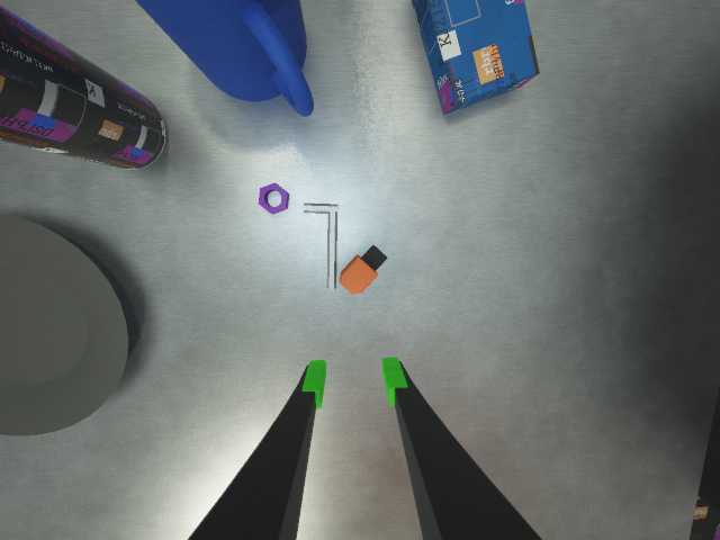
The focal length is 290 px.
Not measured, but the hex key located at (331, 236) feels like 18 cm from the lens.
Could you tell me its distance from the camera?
roughly 21.9 cm
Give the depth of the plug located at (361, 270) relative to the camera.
roughly 21.4 cm
